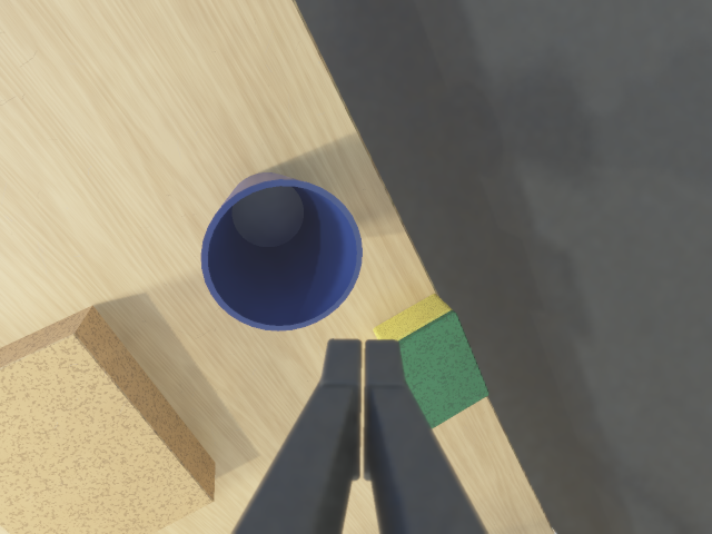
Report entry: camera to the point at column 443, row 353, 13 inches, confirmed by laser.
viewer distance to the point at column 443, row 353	13 inches
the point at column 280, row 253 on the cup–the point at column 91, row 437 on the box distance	6.6 inches
